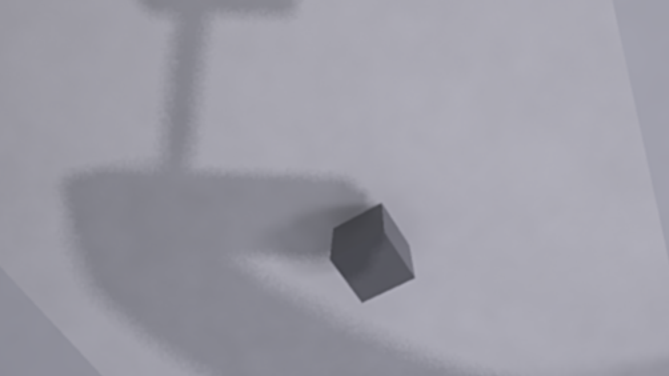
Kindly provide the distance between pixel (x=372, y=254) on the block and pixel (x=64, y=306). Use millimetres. 244 mm
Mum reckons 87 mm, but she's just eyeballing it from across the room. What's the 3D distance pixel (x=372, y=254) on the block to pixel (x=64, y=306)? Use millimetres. 244 mm
